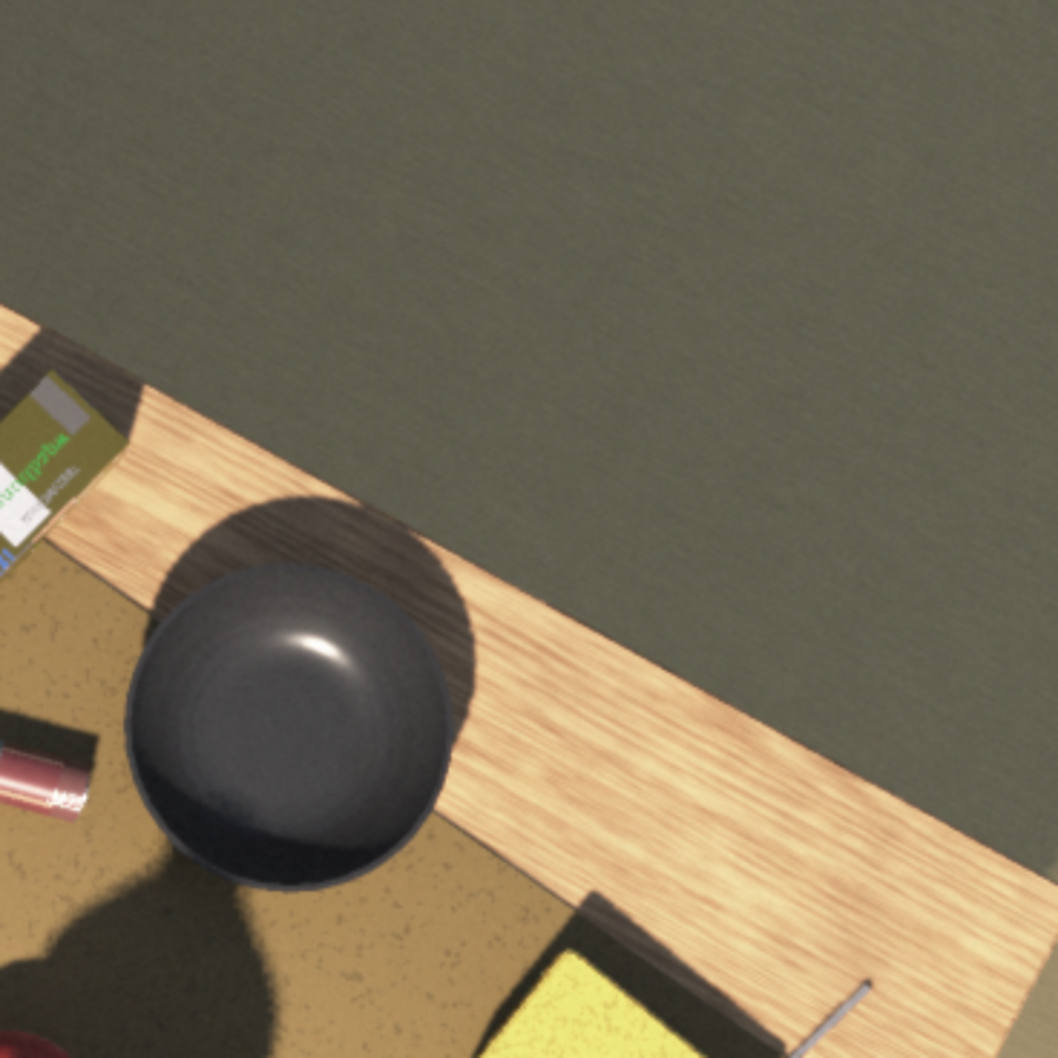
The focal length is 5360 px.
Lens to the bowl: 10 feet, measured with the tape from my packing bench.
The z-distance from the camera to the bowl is 10 feet.
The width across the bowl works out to 0.6 feet.
